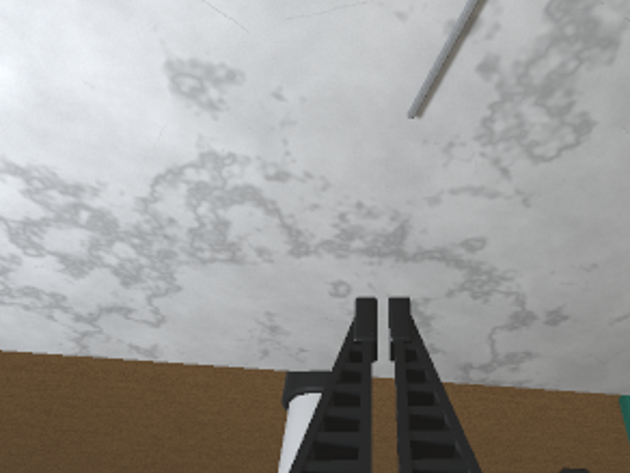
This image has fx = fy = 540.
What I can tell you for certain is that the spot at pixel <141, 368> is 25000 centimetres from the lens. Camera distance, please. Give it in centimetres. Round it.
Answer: I think there's been a mix-up: it looks like 247 centimetres, not 25000 centimetres.
